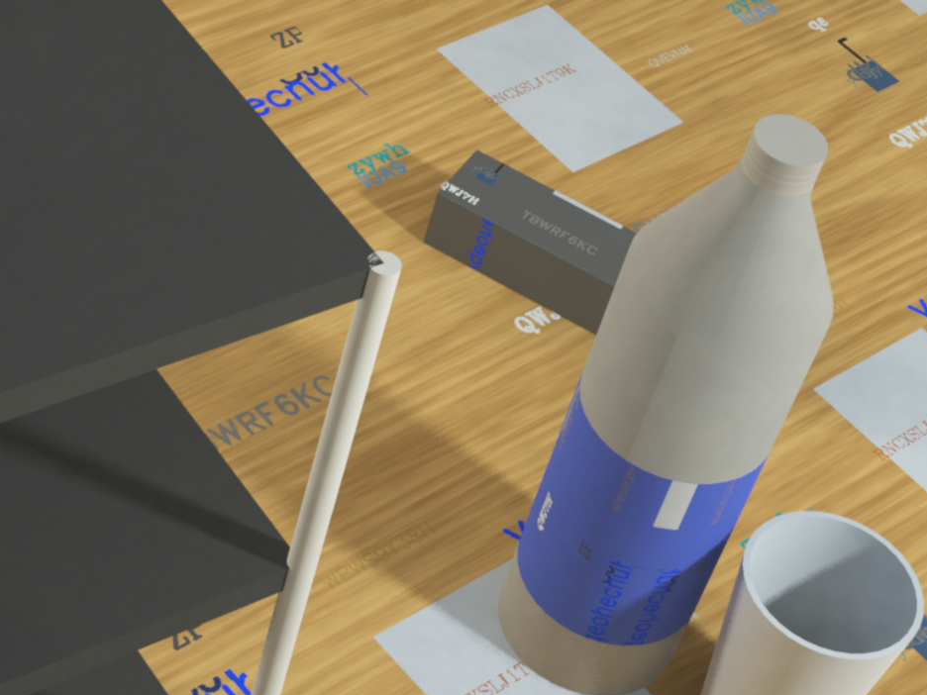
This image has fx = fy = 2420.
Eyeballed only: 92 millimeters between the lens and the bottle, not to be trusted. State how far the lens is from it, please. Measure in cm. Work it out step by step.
Physical span ~ 8.6 cm
Endpoints: (587, 359), (772, 446)
Span in the image = sqrt((772 - 587)**2 + (446 - 359)**2) = 204 px
Distance = focal length * physical span / span in the image = 2420 * 8.6 / 204 = 102.0 cm
